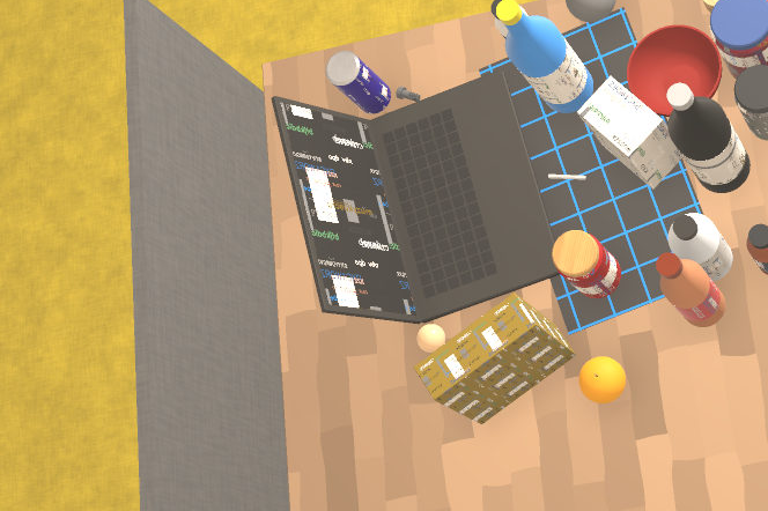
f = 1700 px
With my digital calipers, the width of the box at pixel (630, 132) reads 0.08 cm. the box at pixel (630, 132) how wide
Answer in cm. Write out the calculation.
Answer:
0.08 cm can't be right, so I'll go by the picture.
Distance ~ 224.5 cm
Opposite edges: (613, 153), (651, 109)
Span in the image = sqrt((651 - 613)**2 + (153 - 109)**2) = 58 px
Actual span = distance * span in the image / focal length = 224.5 * 58 / 1700 = 7.7 cm
